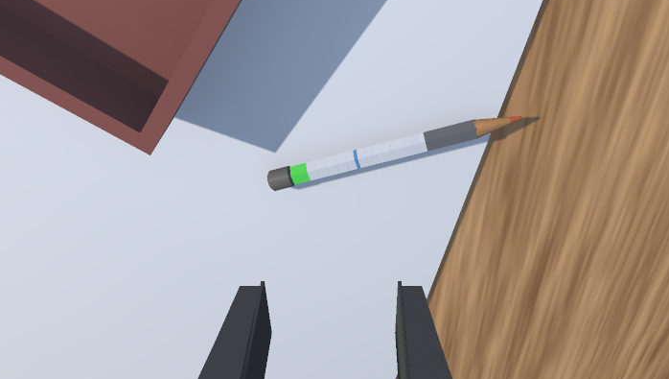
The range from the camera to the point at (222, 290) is 25.6 centimeters.
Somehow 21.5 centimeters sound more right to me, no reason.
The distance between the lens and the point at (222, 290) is 25.6 centimeters.
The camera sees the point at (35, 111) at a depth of 20.7 centimeters.
